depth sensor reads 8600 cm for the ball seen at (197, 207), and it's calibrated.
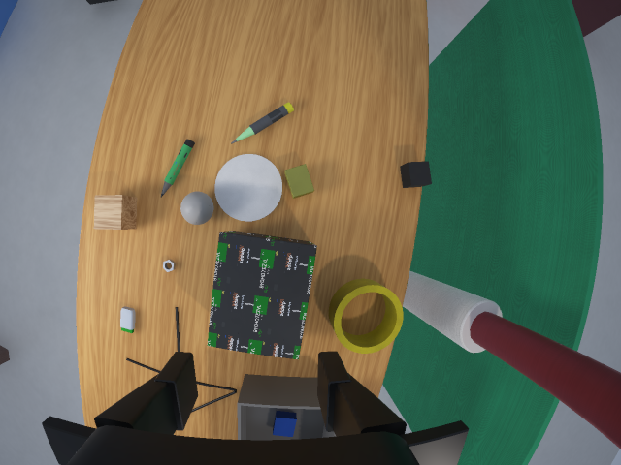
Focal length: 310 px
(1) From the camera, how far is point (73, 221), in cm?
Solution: Approximately 123.1 cm.
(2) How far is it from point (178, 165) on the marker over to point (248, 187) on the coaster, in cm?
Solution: My estimate is 10.5 cm.
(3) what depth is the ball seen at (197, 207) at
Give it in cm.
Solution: I think there's been a mix-up: it looks like 36.8 cm, not 8600 cm.
